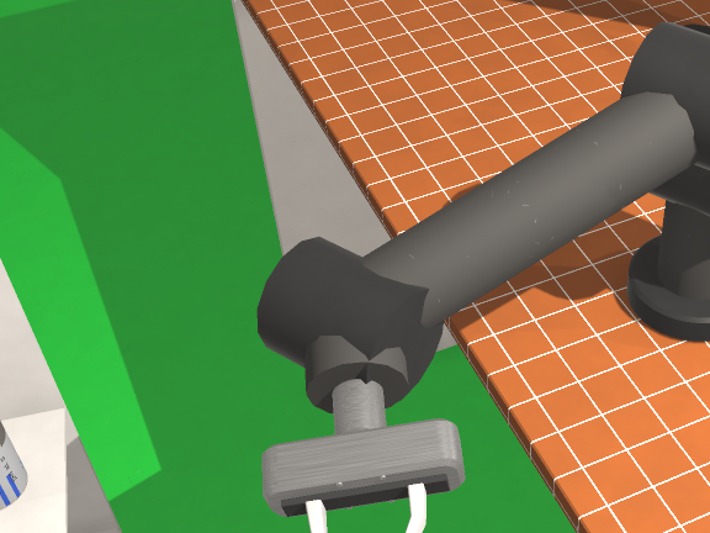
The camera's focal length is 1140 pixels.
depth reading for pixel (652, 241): 48.3 inches.
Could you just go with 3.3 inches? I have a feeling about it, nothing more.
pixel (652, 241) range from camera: 48.3 inches.
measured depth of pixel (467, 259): 37.7 inches.
